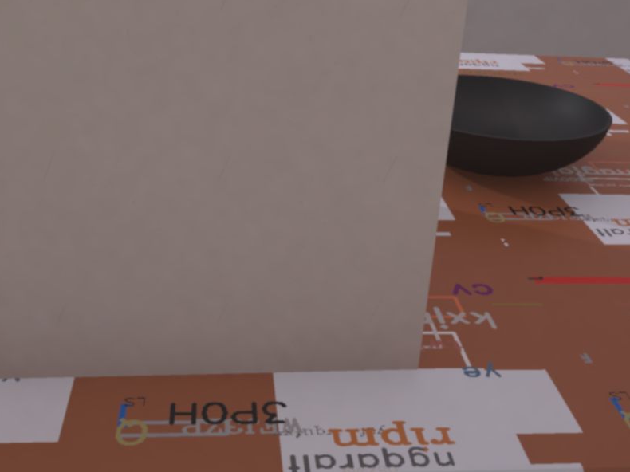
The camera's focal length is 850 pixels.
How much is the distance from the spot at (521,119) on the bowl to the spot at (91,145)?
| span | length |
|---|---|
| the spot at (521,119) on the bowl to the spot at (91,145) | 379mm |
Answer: 379mm
